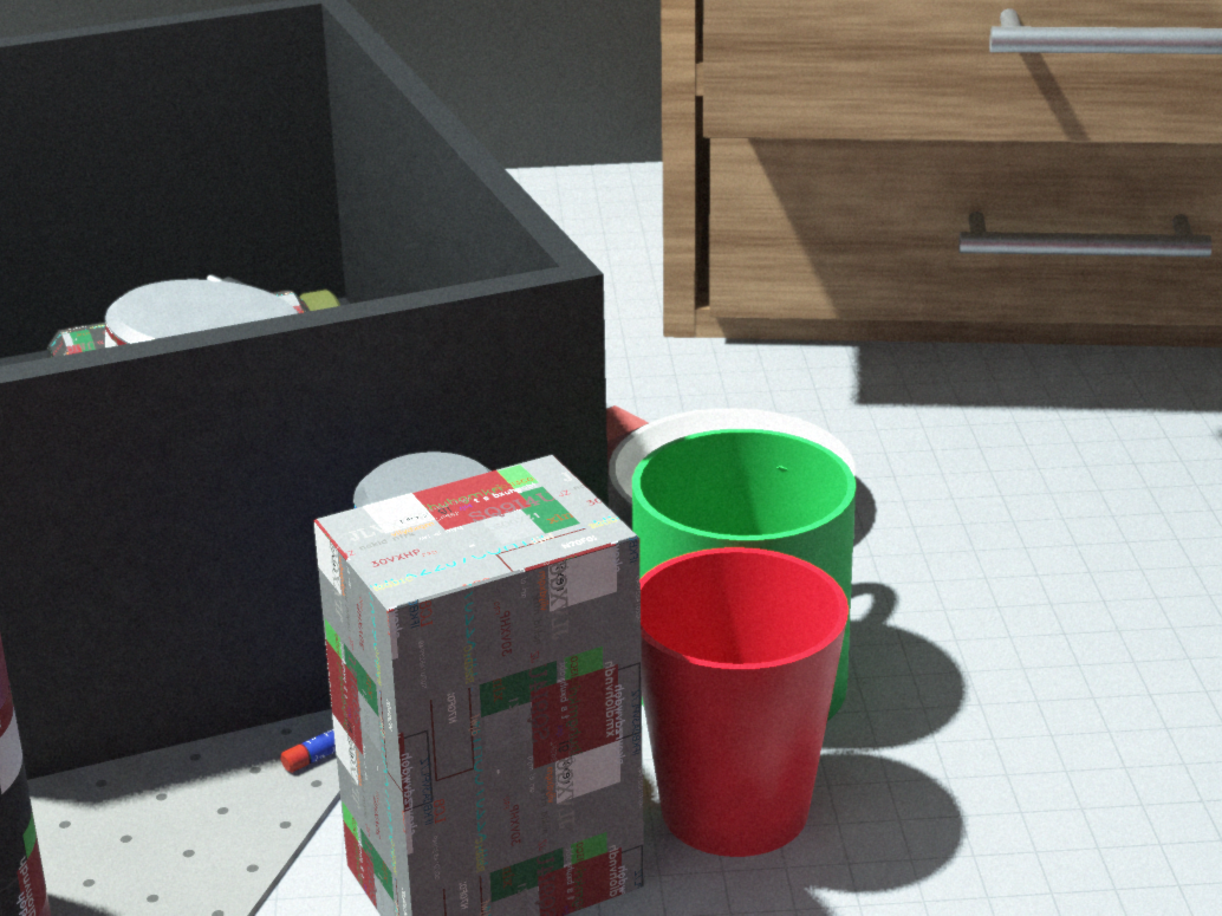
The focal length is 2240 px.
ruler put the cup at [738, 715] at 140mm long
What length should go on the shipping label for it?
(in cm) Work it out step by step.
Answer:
True size = 14.0 cm (from the question)
There's nothing to calculate: the length is 14.0 cm.
